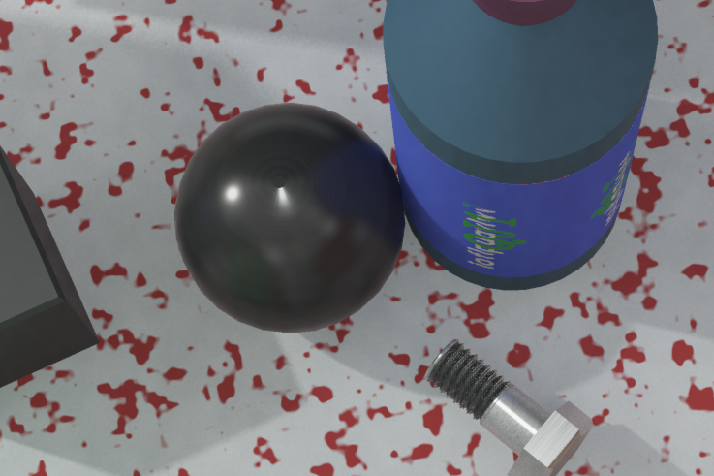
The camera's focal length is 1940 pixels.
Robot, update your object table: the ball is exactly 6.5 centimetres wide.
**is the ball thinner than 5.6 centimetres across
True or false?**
False.

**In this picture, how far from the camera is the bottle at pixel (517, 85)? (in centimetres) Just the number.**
46.5

